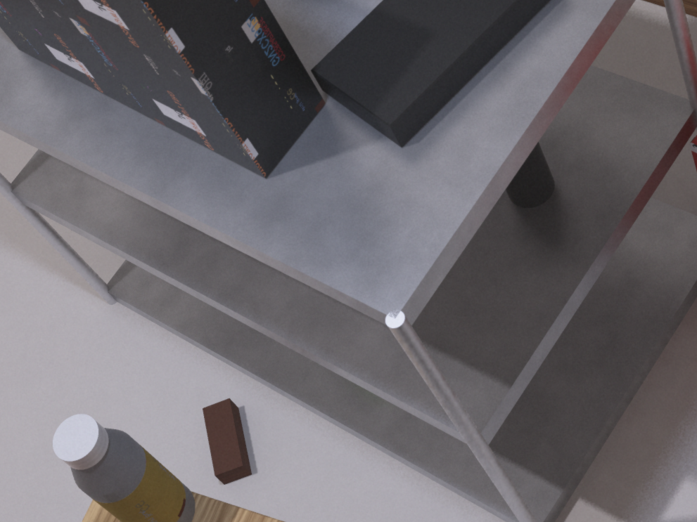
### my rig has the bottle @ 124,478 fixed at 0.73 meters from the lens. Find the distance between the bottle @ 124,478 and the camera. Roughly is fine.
0.73 meters.

